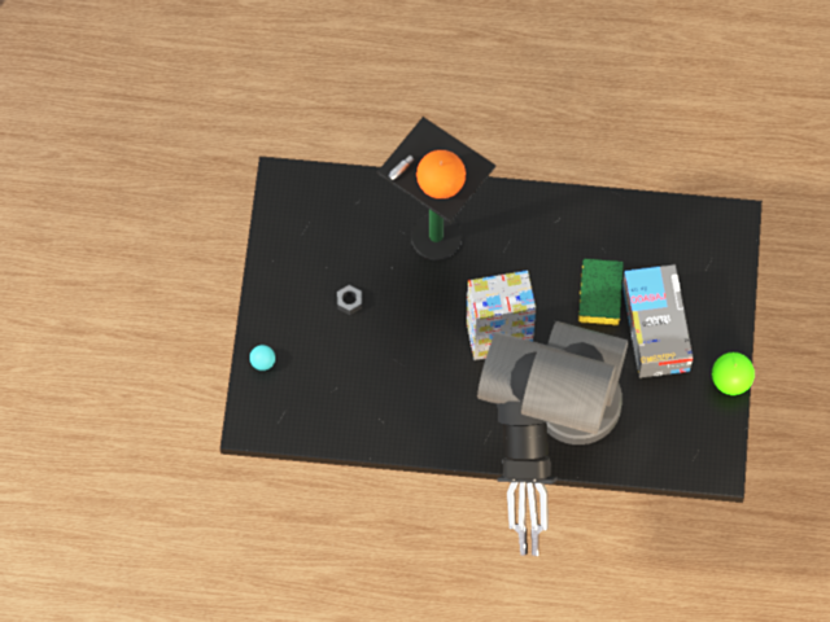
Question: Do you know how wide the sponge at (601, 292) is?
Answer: It measures about 6 cm.

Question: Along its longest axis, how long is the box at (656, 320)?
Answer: About 17 cm.

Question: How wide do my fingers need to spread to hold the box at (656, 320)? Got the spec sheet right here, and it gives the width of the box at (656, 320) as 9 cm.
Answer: Using the given value, 9 cm.

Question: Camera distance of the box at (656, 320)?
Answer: That's 480 cm.

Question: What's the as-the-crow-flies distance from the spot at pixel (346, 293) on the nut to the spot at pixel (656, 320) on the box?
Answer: 53 cm

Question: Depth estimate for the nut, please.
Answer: The depth is 488 cm.

